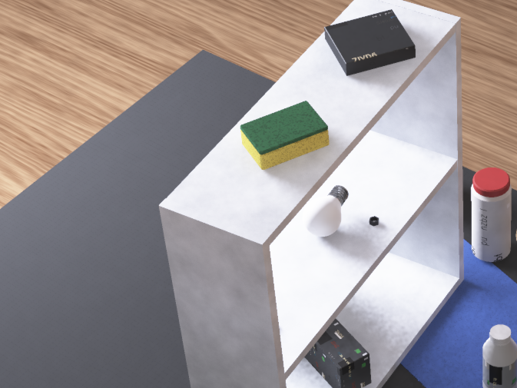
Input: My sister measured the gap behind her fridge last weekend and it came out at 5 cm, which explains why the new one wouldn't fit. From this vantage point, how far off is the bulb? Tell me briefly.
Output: Somewhere near 244 cm.
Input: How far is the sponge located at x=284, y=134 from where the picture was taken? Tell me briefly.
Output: Approximately 221 cm.
